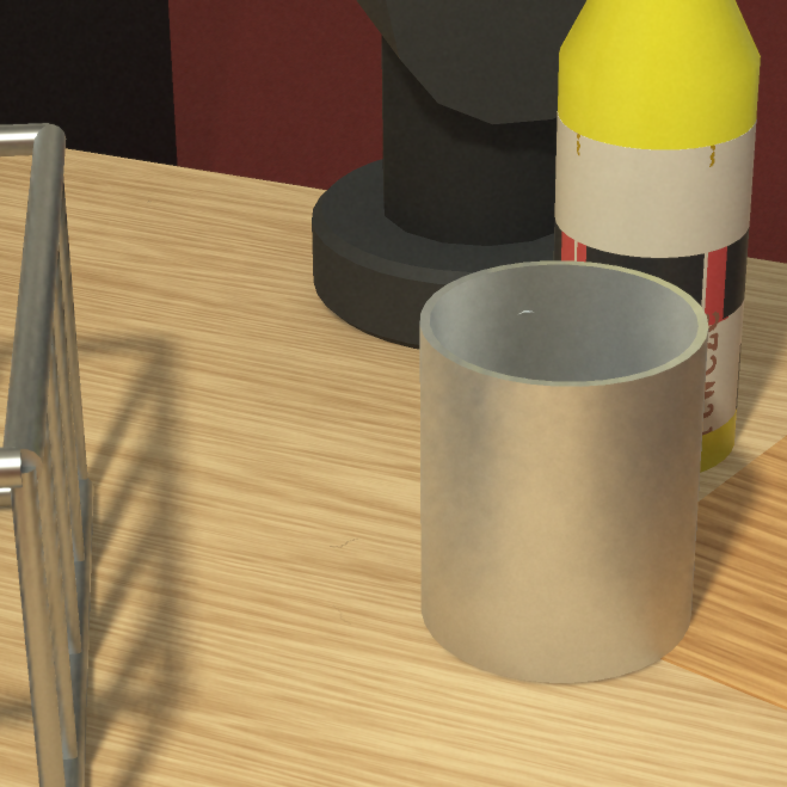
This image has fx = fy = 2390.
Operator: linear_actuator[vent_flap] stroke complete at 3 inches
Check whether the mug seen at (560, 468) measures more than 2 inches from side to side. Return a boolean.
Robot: True
